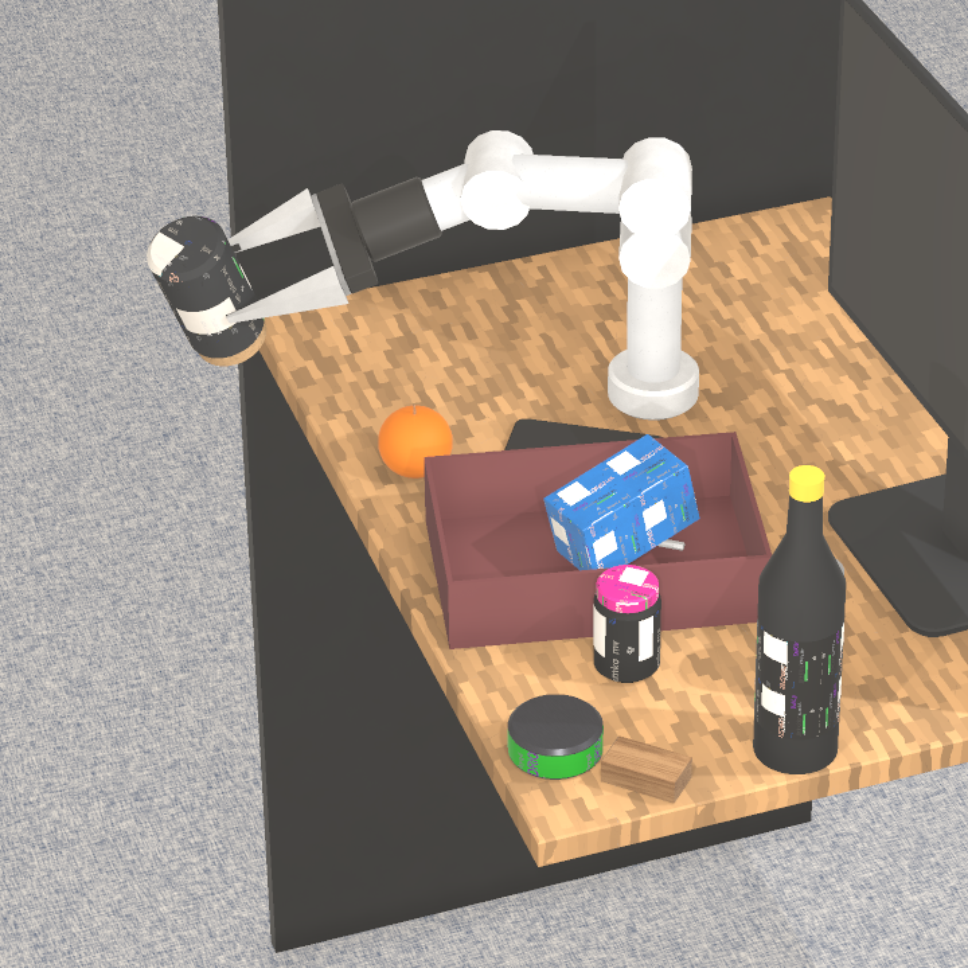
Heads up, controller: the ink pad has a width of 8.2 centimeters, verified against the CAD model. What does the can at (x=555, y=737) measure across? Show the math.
Distance from the camera ~ 366.3 cm
Edges: (508, 736), (602, 736)
Span in the image = 602 - 508 = 94 px
Focal length ~ 4150 px
True span = distance from the camera * span in the image / focal length = 366.3 * 94 / 4150 = 8.3 cm
